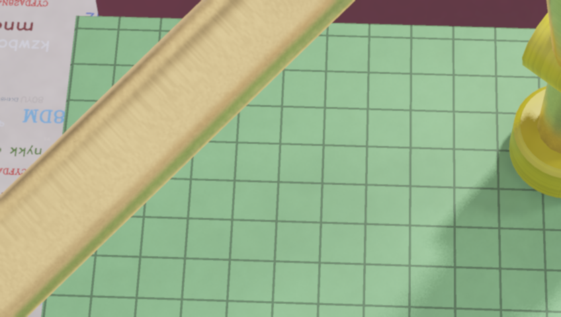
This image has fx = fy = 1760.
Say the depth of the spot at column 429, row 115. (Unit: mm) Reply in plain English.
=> It's 1188mm away.
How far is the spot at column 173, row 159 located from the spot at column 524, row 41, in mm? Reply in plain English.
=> The distance is about 572mm.
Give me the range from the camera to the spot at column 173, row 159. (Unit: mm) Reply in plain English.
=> Estimated at 691mm.
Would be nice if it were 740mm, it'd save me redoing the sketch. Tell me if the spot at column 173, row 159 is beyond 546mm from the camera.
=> Yes.
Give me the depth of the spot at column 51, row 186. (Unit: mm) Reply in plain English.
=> I'd say 683mm.
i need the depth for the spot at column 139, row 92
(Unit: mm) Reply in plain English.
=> I'd say 684mm.
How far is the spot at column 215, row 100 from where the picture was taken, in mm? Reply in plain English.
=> It's 686mm away.
